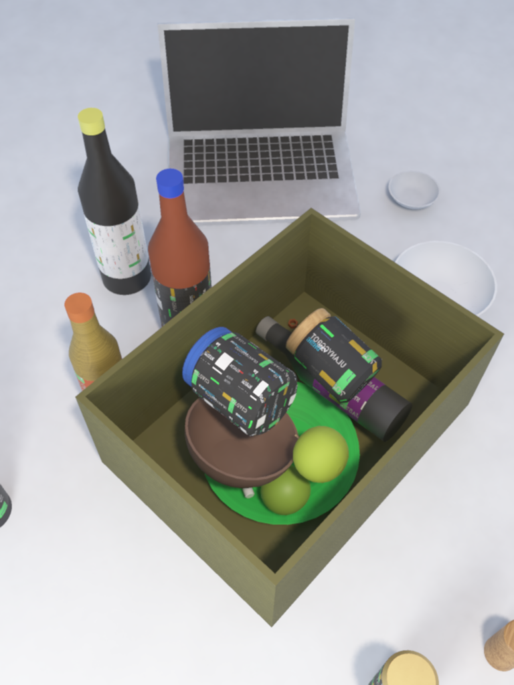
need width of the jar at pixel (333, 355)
0.07 metres

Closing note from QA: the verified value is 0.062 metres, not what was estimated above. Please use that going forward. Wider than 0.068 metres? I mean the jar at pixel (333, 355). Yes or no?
no

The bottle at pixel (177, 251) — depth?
0.757 metres

